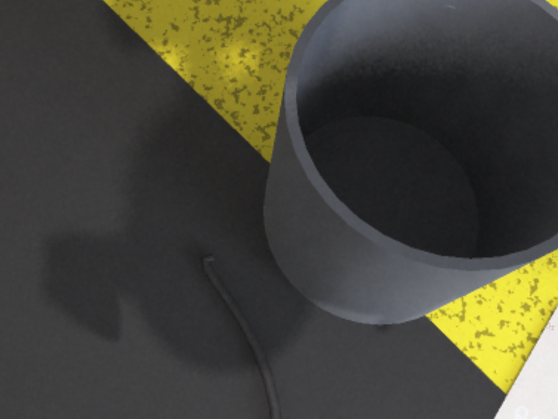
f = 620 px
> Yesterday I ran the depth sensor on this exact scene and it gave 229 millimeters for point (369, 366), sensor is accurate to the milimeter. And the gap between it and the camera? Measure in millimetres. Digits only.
229
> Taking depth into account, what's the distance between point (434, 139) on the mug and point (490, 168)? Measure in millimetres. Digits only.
31
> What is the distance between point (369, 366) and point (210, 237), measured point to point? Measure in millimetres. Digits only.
77
